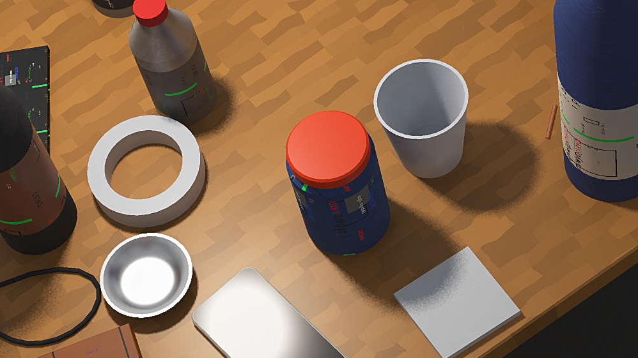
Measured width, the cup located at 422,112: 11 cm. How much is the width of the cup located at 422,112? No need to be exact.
11 cm
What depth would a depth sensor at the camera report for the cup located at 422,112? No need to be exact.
229 cm
